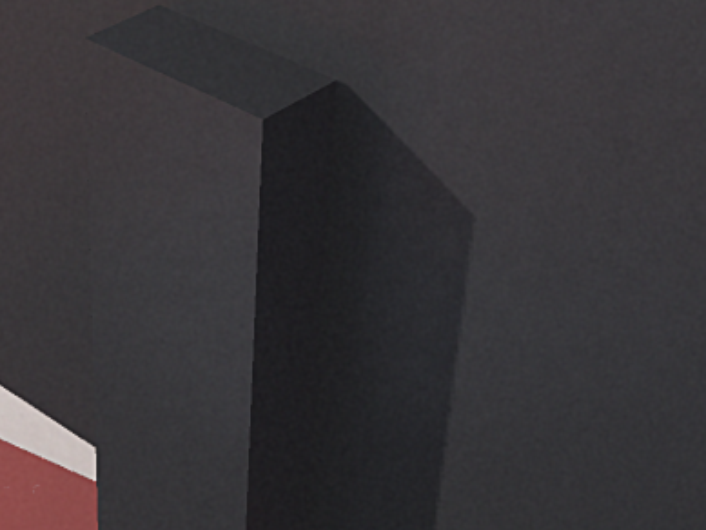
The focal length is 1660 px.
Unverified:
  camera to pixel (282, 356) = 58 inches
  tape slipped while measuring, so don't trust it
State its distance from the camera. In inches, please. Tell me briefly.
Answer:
Somewhere near 15.8 inches.
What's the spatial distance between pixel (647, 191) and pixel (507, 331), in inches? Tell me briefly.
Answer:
My estimate is 2.1 inches.
